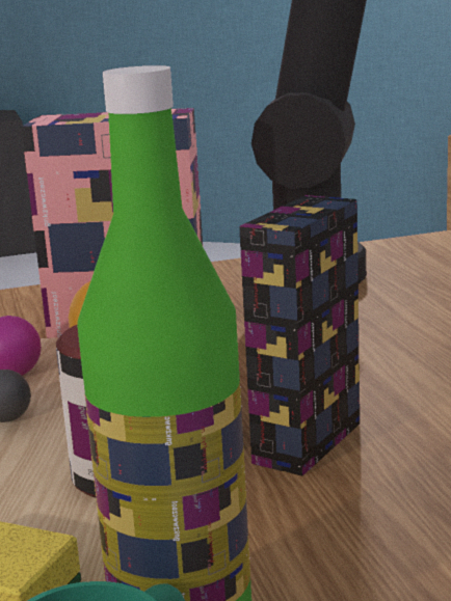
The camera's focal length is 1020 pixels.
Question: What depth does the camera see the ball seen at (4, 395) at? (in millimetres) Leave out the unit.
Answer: 803

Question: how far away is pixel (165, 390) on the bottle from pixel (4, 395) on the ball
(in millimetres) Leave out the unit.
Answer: 374

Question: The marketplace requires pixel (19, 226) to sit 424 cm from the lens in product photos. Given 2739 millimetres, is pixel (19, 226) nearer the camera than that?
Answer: nope

